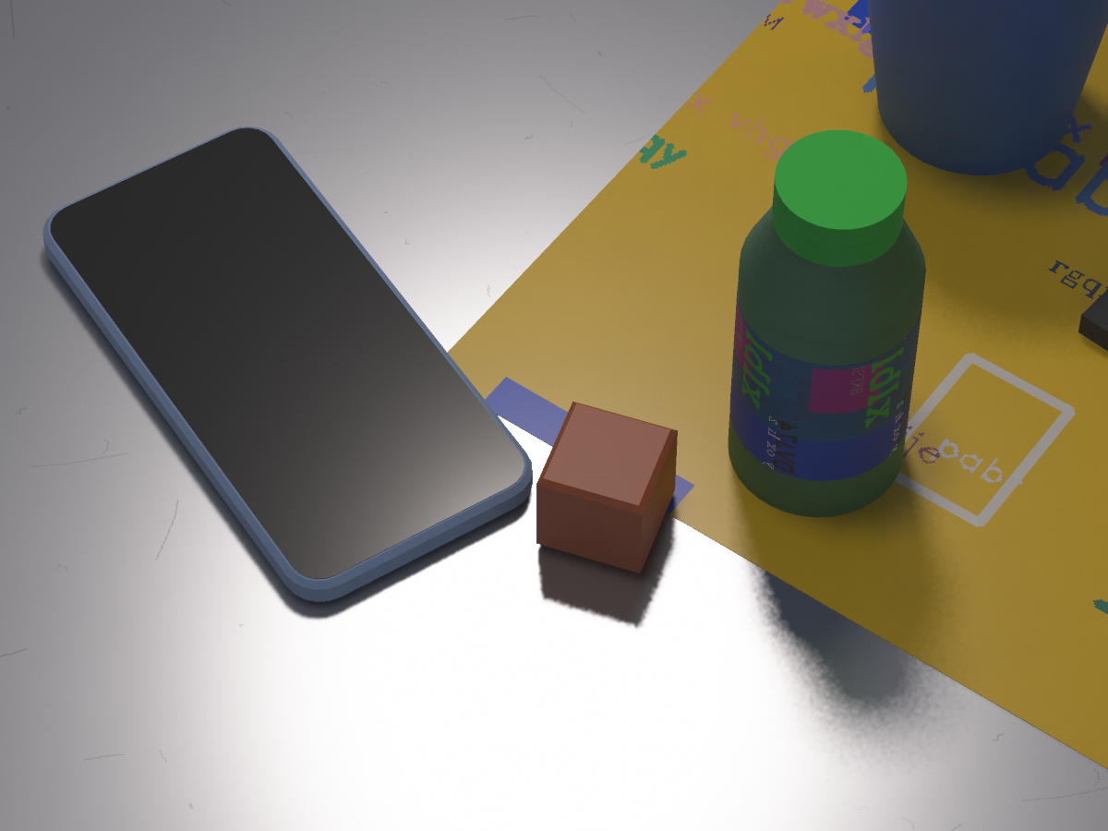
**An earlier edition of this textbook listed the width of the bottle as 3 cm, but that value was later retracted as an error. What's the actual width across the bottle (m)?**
about 0.043 metres

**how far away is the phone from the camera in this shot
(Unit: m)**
about 0.933 metres

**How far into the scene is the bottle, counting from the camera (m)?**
about 0.859 metres

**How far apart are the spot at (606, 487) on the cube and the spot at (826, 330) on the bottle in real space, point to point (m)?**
about 0.068 metres

